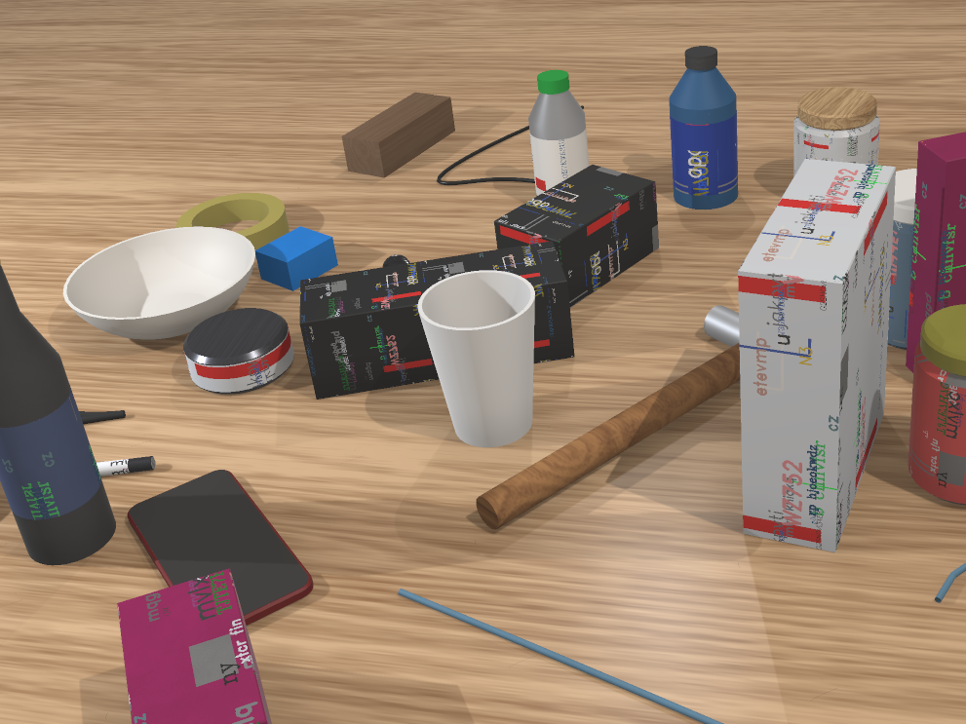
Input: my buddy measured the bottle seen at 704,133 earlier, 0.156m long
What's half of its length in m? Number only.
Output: 0.078
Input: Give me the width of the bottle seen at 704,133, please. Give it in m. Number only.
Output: 0.062
